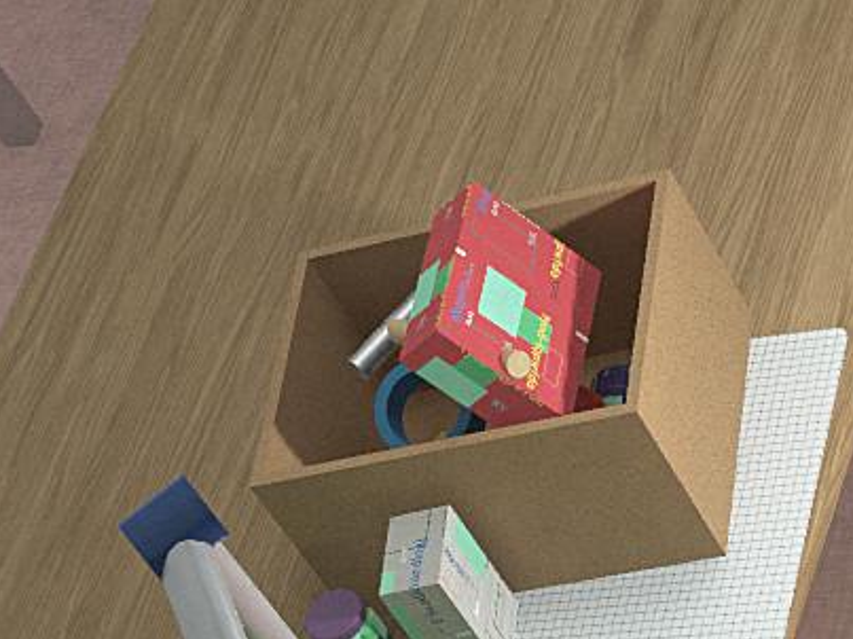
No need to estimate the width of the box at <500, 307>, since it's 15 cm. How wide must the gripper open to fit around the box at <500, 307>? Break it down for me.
Real size ≈ 15.0 cm, as given
So the width is 15.0 cm.
